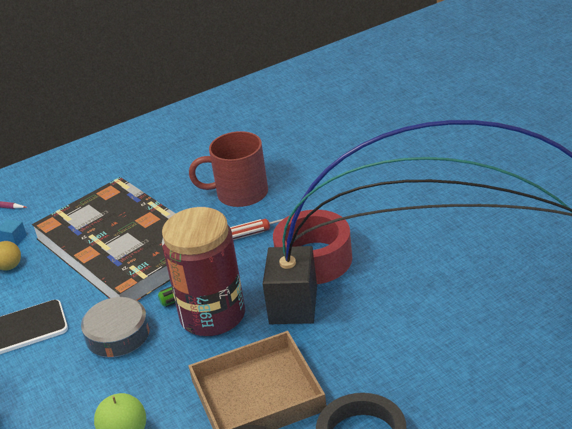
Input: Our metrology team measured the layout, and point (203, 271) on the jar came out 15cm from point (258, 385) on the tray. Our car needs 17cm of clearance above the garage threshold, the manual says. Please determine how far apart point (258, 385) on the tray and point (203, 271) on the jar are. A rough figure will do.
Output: 15cm
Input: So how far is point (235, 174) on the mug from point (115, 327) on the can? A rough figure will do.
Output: 31cm
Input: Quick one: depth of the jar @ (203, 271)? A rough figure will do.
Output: 117cm
